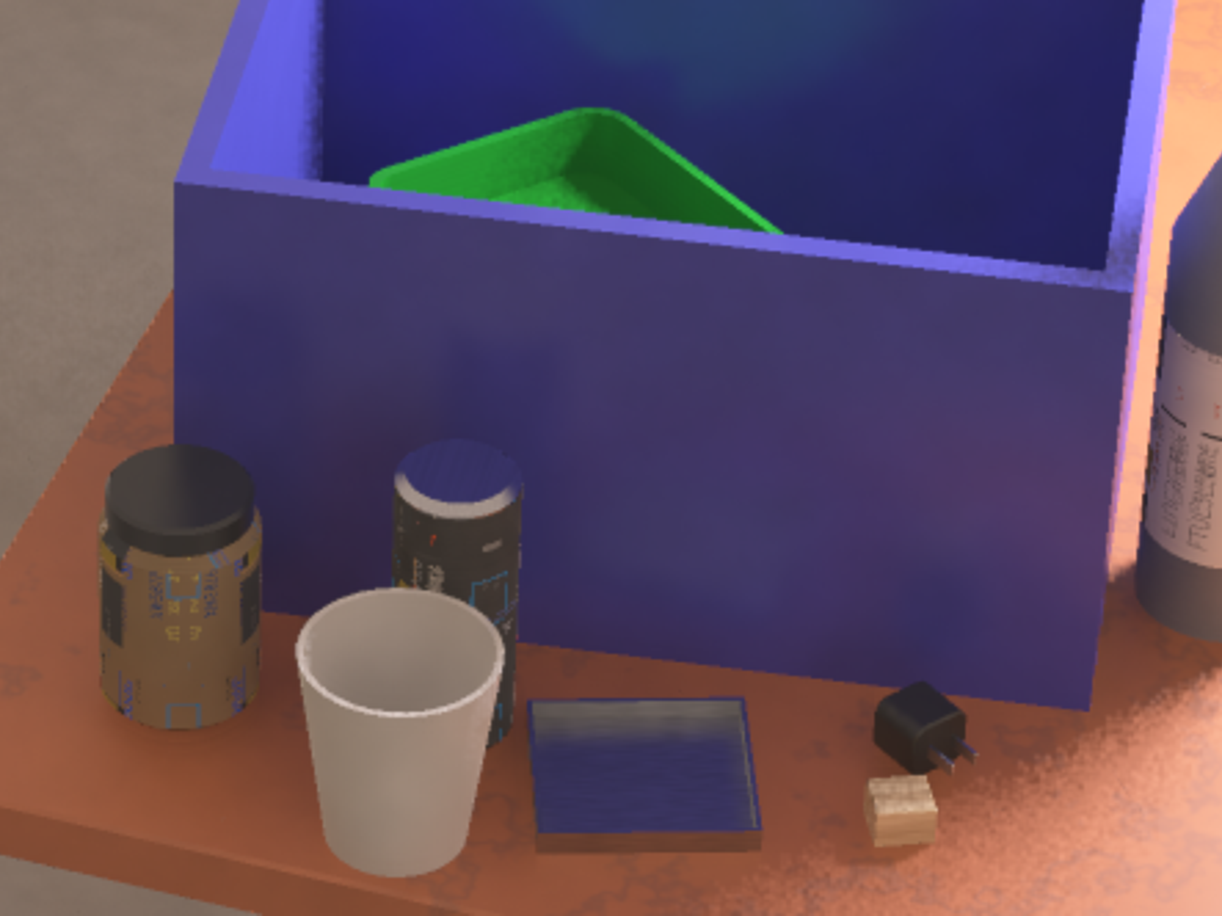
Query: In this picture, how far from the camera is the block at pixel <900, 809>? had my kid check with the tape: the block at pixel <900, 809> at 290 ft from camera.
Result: 290 ft can't be right. It looks like about 8.9 ft.
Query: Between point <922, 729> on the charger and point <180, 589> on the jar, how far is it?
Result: It comes to 1 ft.
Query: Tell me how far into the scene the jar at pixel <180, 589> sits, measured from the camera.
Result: I'd say 8.9 ft.
